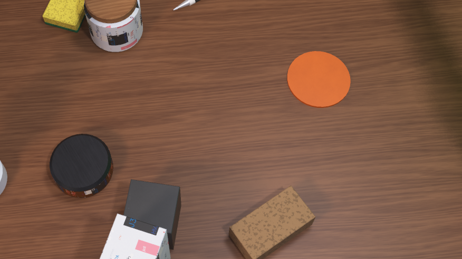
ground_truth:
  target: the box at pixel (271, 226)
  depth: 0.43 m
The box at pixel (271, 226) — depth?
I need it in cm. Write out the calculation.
Depth ≈ 43.0 cm (from the question)
Answer: 43.0 cm
